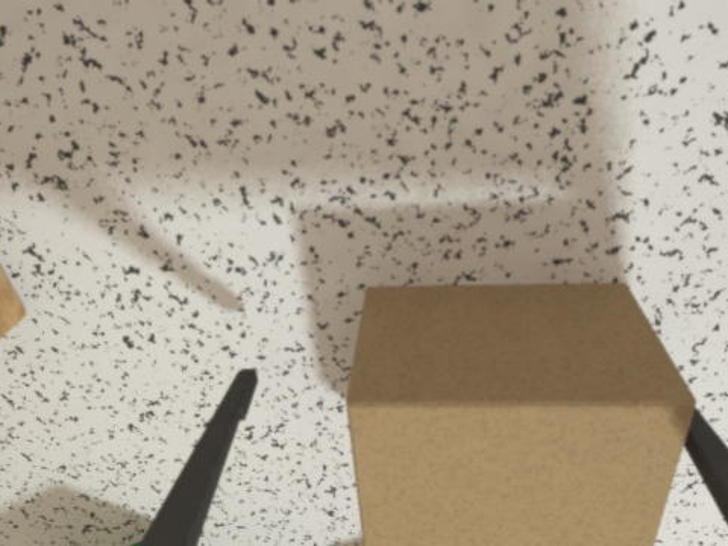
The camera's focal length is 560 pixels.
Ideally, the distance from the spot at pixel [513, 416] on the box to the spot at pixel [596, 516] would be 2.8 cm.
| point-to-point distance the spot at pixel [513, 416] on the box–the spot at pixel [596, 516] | 3.9 cm. |
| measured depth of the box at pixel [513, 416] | 11.6 cm. |
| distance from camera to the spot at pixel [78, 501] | 22.3 cm. |
